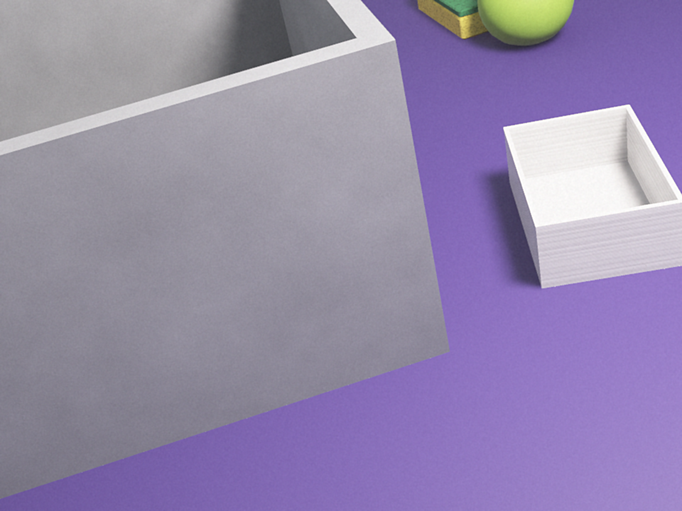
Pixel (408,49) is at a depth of 81 cm.
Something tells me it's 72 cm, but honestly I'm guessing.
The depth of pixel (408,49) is 81 cm.
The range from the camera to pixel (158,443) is 48 cm.
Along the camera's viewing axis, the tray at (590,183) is 59 cm out.
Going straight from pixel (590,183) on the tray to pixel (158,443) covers 30 cm.
